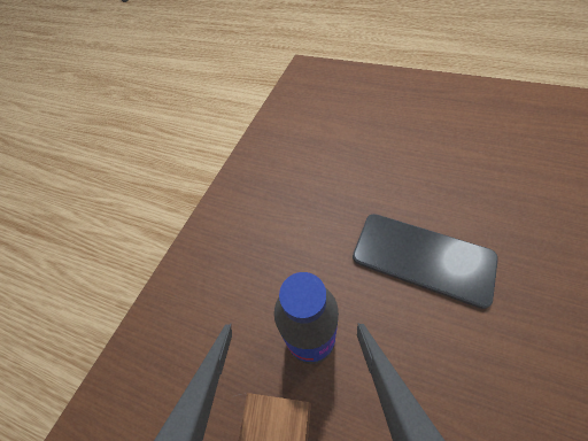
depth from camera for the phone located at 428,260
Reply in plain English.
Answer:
I'd say 0.323 m.
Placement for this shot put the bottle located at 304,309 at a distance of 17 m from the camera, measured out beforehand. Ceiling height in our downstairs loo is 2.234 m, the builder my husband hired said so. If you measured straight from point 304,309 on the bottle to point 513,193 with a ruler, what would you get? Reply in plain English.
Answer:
Just about 0.331 m.
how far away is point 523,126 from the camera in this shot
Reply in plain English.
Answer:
I'd say 0.427 m.
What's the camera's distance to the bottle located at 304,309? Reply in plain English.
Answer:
That 17 m doesn't fit this picture. I'd estimate 0.186 m.
